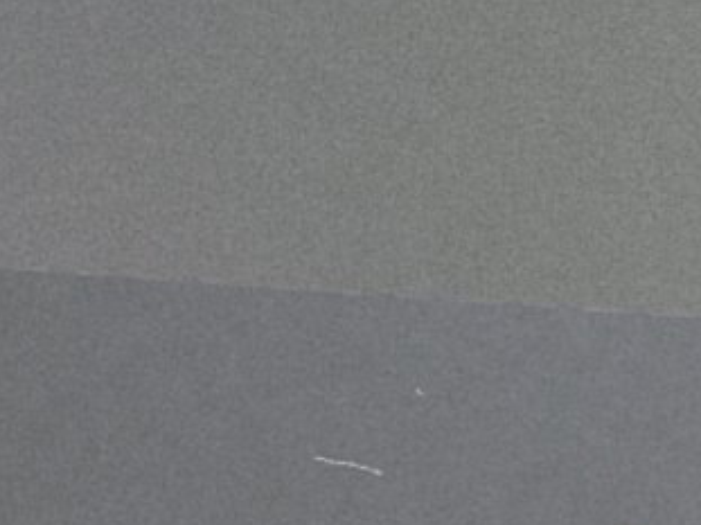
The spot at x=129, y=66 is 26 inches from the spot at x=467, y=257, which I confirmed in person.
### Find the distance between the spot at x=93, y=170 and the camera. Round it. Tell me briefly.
Along the camera's viewing axis, the spot at x=93, y=170 is 60 inches out.

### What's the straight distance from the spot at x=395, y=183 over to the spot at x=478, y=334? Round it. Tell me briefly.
Straight-line distance, the spot at x=395, y=183 to the spot at x=478, y=334: 38 inches.

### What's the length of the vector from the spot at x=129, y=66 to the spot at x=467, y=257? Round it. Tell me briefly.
The distance from the spot at x=129, y=66 to the spot at x=467, y=257 is 26 inches.

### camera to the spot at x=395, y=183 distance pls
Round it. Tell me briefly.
Seen from the camera, the spot at x=395, y=183 lies at a depth of 54 inches.

